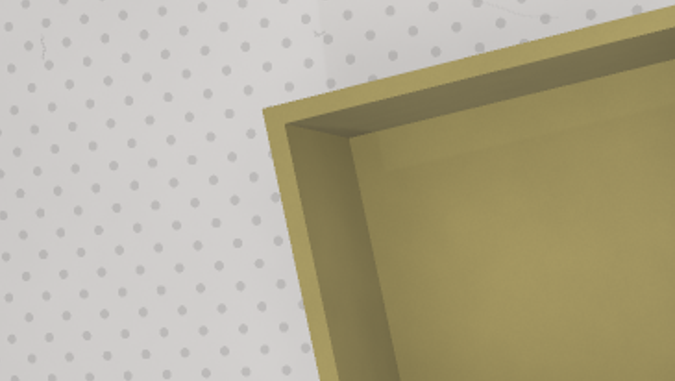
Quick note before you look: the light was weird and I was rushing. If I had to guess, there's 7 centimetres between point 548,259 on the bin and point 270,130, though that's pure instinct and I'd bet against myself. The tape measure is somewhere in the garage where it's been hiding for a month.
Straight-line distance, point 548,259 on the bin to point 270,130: 9 centimetres.
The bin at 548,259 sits 34 centimetres from the camera.
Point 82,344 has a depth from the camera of 39 centimetres.
